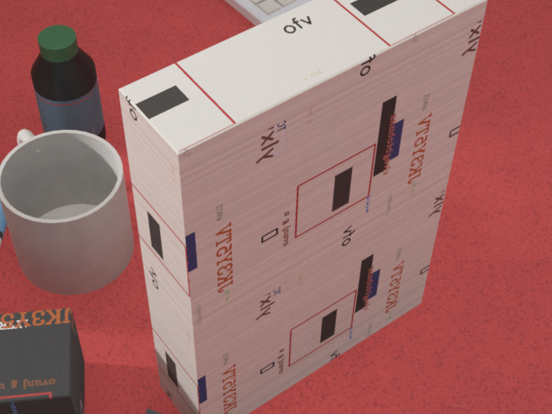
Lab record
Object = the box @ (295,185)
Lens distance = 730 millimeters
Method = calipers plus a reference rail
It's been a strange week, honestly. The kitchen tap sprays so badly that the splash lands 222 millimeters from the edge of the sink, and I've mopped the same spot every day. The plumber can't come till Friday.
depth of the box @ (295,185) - 730 millimeters
